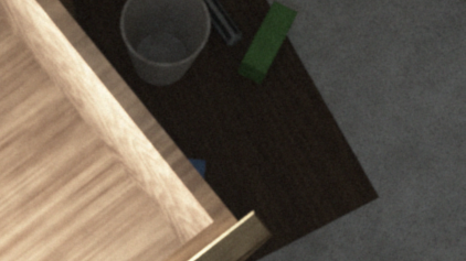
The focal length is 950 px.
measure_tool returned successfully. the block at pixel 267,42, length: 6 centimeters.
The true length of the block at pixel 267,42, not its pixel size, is 6 centimeters.
